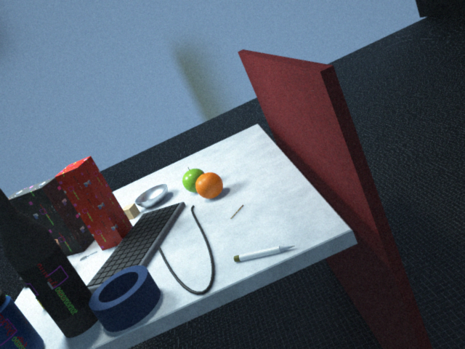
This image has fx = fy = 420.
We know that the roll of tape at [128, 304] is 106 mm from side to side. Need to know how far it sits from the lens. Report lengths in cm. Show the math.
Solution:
Real size ≈ 10.6 cm (your figure)
Edges: (97, 317), (153, 280)
Size in pixels = √((153 - 97)² + (317 - 280)²) = 67 px
Depth = focal length × real size / size in pixels = 420 × 10.6 / 67 = 66.4 cm
